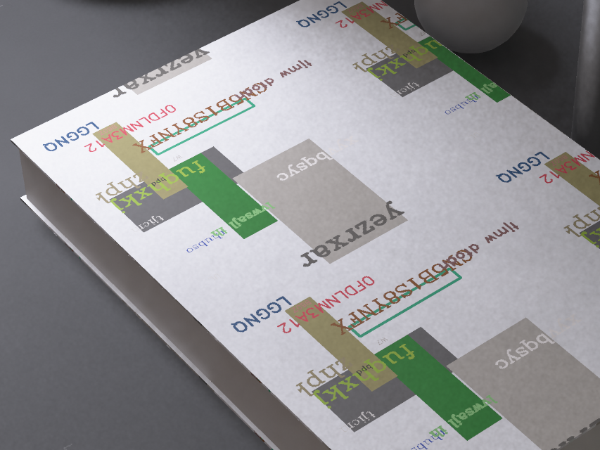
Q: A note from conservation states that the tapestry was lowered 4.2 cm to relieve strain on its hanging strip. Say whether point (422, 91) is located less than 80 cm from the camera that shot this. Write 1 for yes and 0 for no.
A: 1
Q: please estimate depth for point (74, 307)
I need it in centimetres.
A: 64.7 cm.
